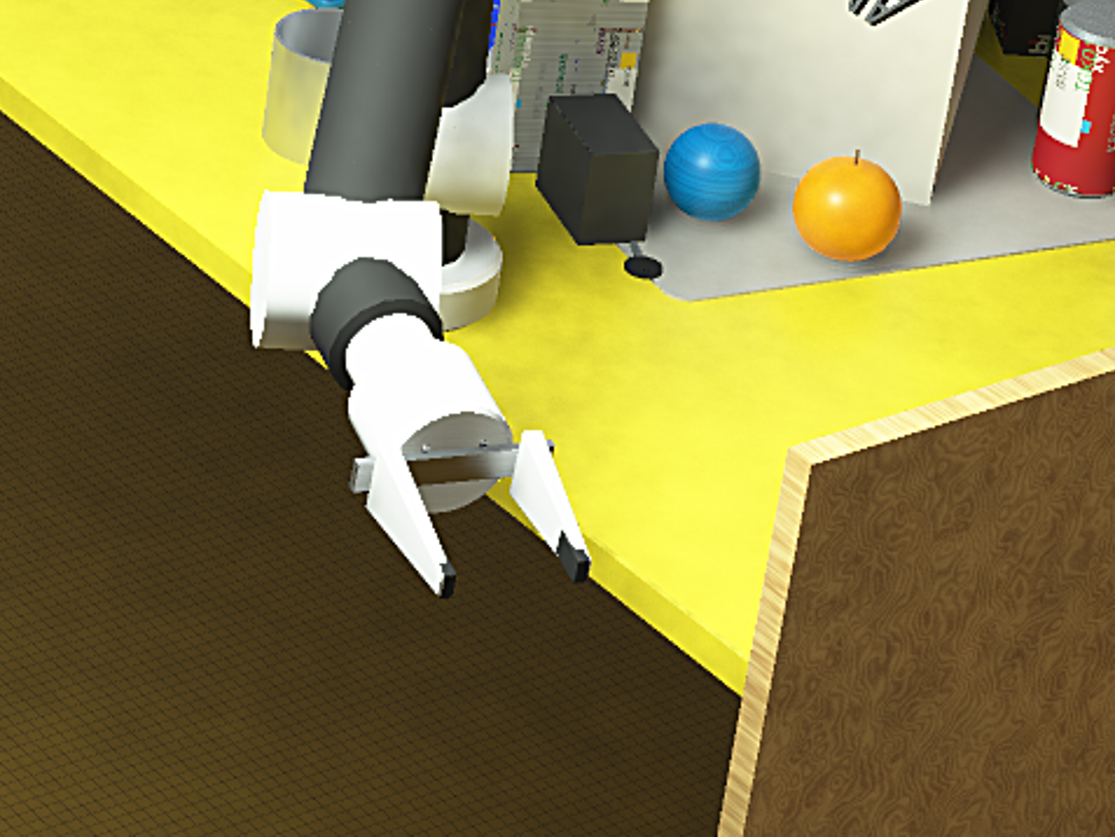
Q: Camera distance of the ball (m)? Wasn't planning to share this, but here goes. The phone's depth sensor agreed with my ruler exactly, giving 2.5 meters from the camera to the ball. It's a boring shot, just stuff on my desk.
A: It's 2.5 meters away.
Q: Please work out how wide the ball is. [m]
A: 0.05 meters wide.
